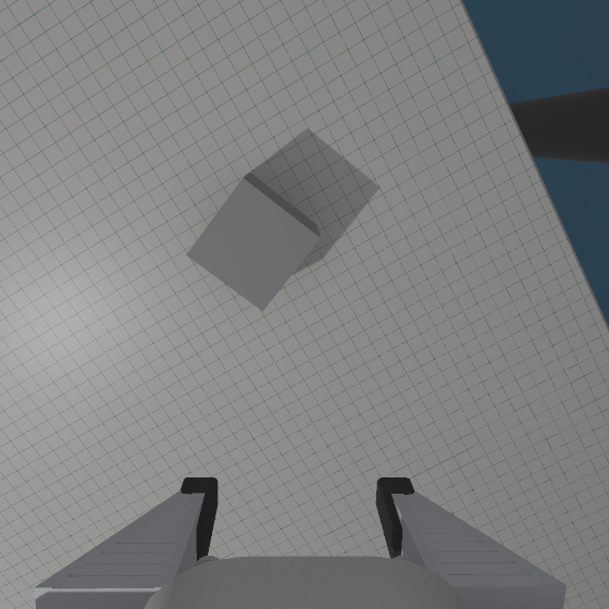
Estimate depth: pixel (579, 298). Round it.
37 centimeters
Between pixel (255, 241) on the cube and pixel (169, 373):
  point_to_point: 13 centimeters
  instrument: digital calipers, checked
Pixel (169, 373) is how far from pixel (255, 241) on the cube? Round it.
13 centimeters
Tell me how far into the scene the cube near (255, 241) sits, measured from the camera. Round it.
32 centimeters
